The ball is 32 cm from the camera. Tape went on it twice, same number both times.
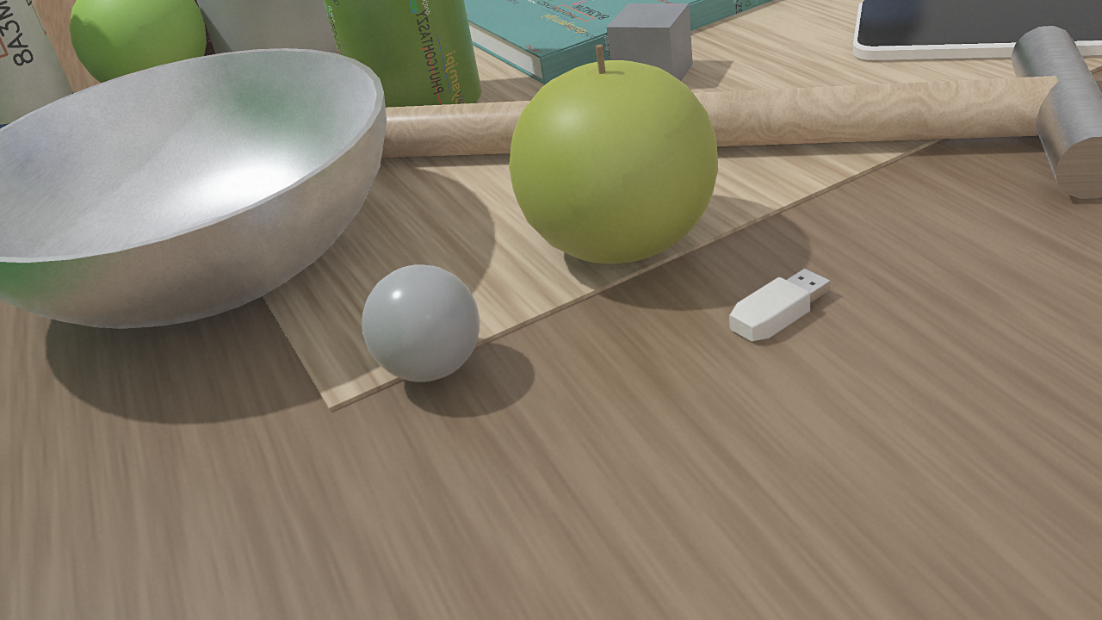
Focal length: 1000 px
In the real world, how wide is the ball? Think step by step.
Depth ≈ 32.0 cm (your figure)
Opposite edges: (379, 364), (462, 281)
Size in the image = √((462 - 379)² + (364 - 281)²) = 117 px
Actual size = depth · size in the image / focal length = 32.0 · 117 / 1000 = 3.7 cm
